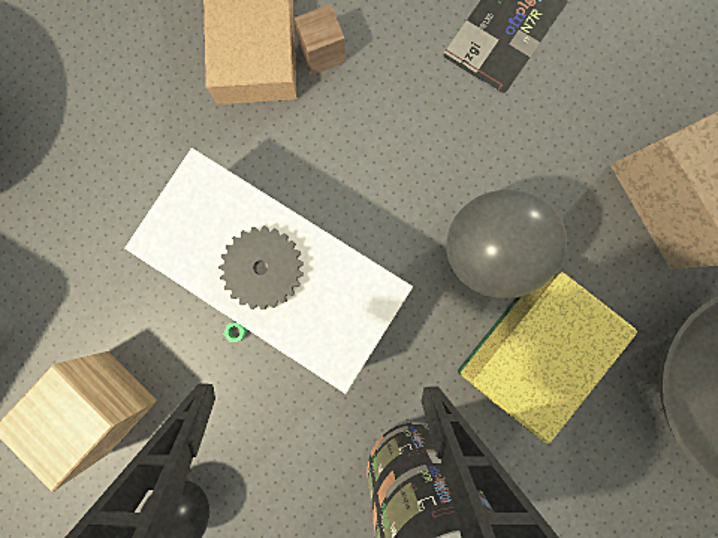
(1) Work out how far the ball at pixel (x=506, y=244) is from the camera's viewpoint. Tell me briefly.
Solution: That's 201 millimeters.
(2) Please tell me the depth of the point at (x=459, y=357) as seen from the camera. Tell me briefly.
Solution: The point at (x=459, y=357) sits about 260 millimeters away.
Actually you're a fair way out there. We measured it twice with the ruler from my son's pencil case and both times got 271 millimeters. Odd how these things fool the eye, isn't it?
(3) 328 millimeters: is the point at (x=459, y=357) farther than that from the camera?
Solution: No.
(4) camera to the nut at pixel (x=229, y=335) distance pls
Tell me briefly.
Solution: The camera is 259 millimeters from the nut at pixel (x=229, y=335).
